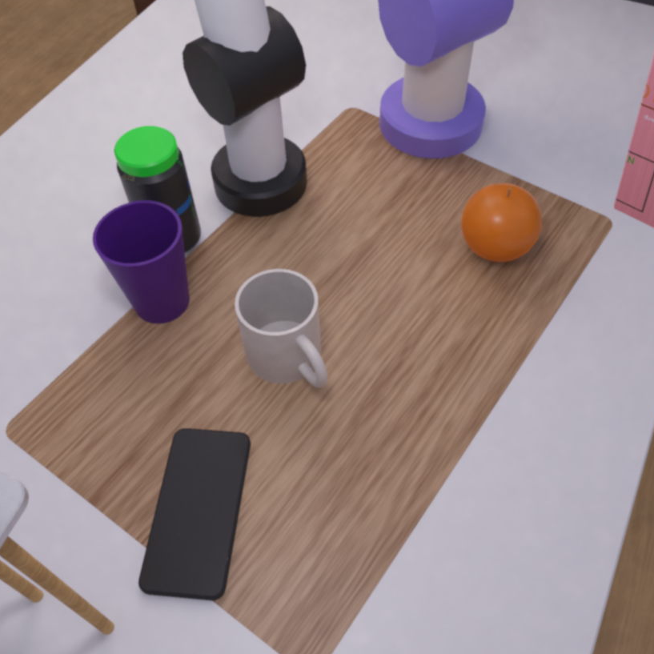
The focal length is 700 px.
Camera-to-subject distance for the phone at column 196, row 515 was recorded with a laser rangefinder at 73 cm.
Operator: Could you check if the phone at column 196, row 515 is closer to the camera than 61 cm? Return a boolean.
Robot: false
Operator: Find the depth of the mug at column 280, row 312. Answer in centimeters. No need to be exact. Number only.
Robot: 86
